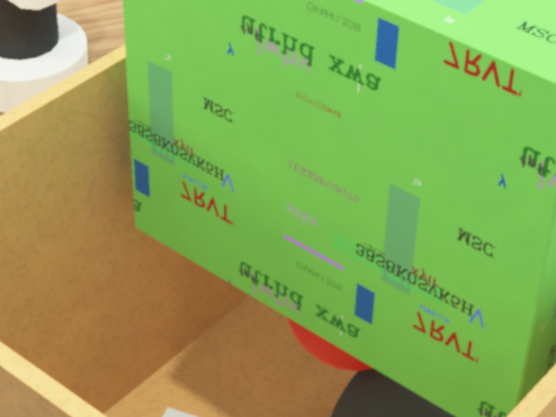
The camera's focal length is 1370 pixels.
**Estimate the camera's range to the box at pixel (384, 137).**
About 20 in

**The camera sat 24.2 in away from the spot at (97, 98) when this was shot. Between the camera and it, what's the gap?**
24.2 in

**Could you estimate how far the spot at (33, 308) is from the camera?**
About 25.5 in

